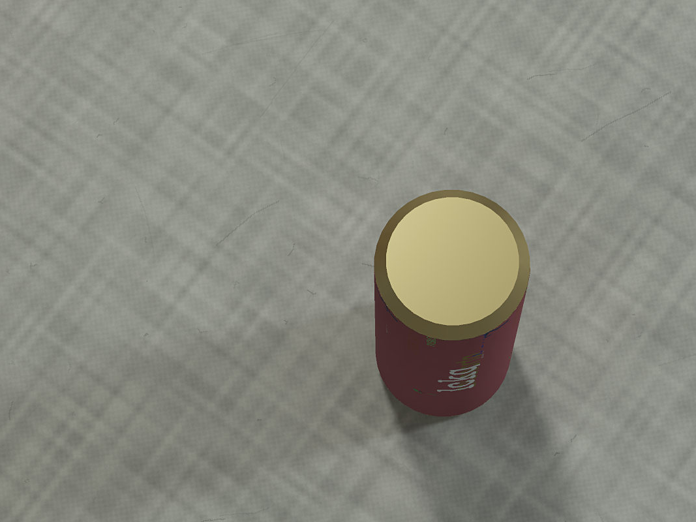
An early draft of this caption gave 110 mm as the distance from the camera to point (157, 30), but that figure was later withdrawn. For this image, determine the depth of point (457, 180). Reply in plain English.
Measured from the camera, point (457, 180) is 903 mm away.
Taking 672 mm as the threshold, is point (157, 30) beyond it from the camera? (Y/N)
Y
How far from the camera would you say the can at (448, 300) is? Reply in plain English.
The camera depth at the can at (448, 300) is 751 mm.
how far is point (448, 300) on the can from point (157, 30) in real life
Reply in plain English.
The vector from point (448, 300) on the can to point (157, 30) has a length of 232 mm.
